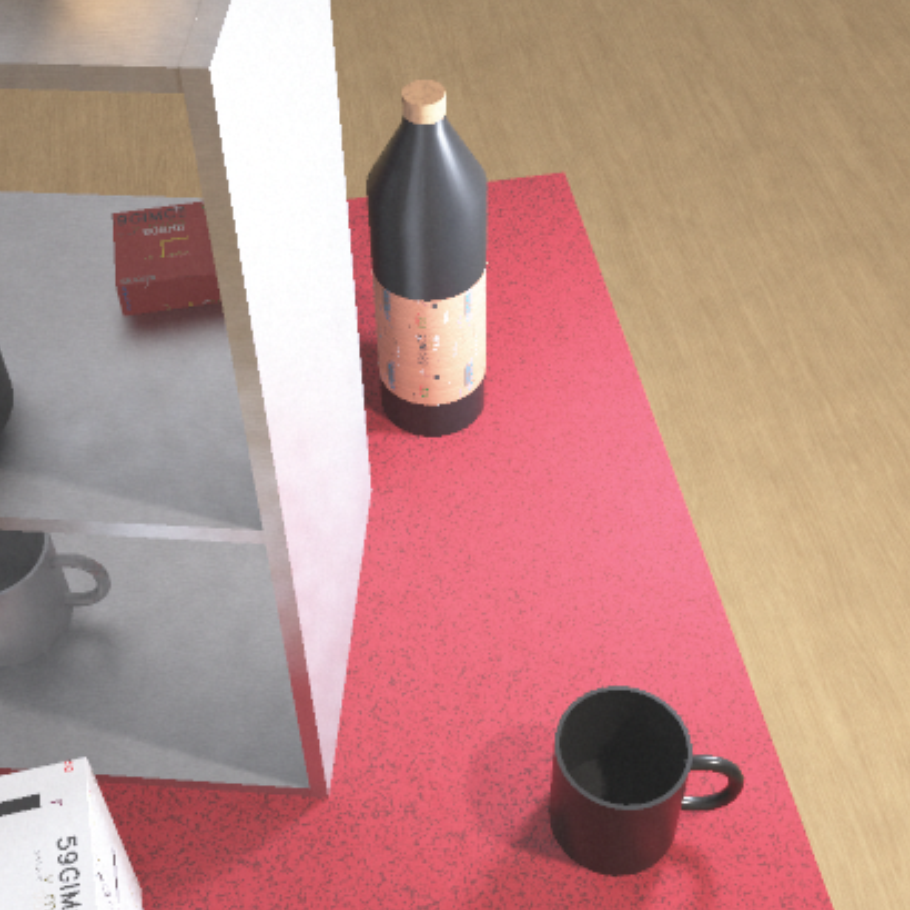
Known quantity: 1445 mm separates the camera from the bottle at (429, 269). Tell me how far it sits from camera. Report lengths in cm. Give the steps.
Depth = 144.5 cm (your figure)
So the depth is 144.5 cm.
